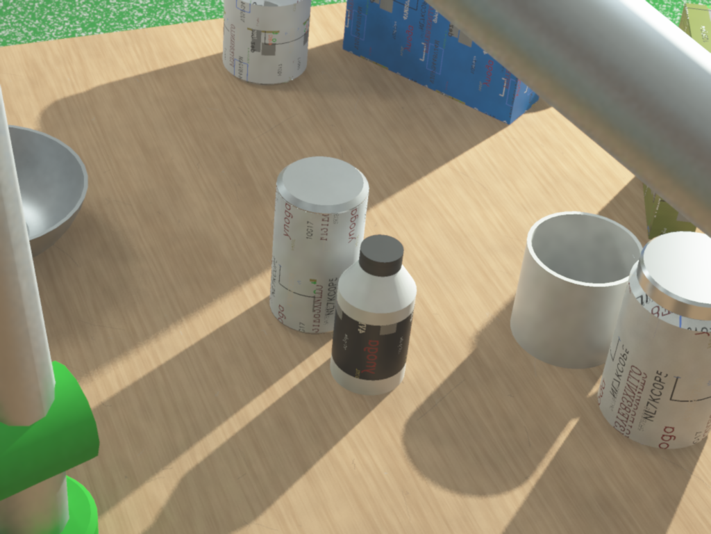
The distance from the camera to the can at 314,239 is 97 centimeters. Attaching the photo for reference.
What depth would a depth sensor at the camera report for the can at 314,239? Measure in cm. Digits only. 97
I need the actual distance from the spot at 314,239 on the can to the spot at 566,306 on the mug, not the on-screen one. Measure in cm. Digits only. 18.4
